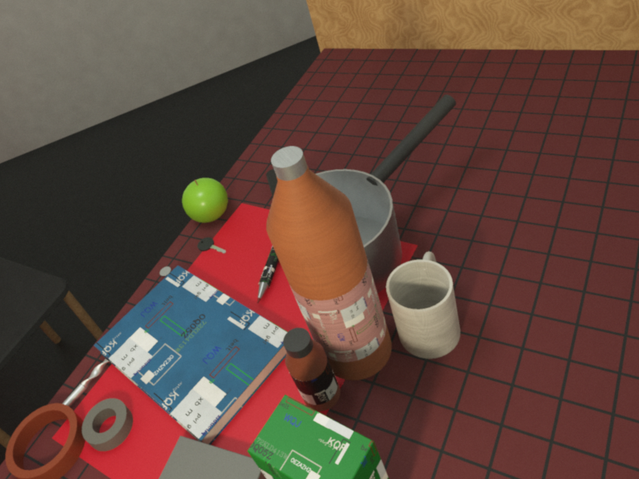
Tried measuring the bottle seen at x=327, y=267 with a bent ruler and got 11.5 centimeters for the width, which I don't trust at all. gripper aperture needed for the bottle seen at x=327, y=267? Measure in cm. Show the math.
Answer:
Distance ≈ 60.2 cm
Opposite edges: (287, 279), (363, 246)
Span in the image = √((363 − 287)² + (279 − 246)²) = 83 px
Focal length ≈ 600 px
Physical span = distance × span in the image ÷ focal length = 60.2 × 83 ÷ 600 = 8.3 cm
